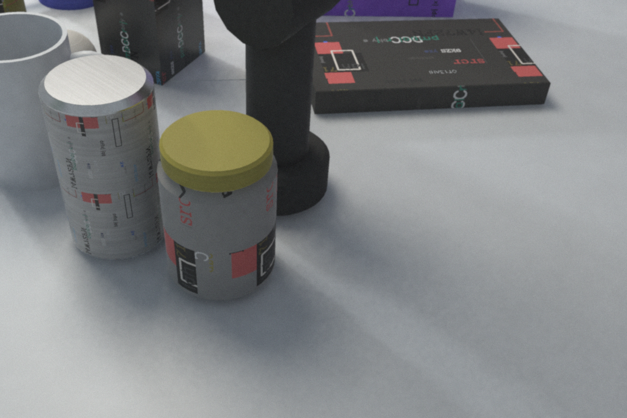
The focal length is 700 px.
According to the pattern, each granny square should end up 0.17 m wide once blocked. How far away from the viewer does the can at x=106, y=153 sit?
0.408 m
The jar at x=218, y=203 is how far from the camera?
0.388 m
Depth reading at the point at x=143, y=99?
0.405 m
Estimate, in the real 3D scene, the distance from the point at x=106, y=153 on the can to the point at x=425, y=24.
0.415 m
